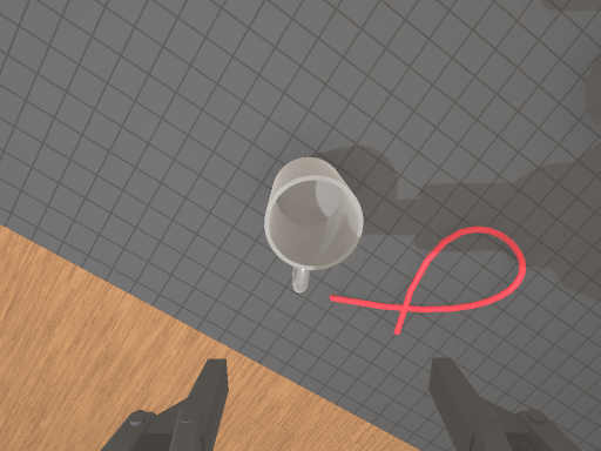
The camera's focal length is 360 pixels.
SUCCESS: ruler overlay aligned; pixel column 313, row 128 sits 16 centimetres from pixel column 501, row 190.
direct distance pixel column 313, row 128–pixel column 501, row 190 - 16 centimetres
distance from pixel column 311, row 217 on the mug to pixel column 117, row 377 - 130 centimetres
